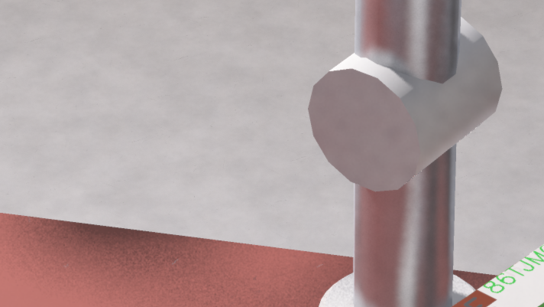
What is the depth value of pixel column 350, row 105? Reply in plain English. The camera is separated from pixel column 350, row 105 by 5.1 ft.
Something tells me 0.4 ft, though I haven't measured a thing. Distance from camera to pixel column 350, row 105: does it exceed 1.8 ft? Yep.
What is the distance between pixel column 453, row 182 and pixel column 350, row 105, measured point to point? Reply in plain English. Straight-line distance, pixel column 453, row 182 to pixel column 350, row 105: 0.3 ft.
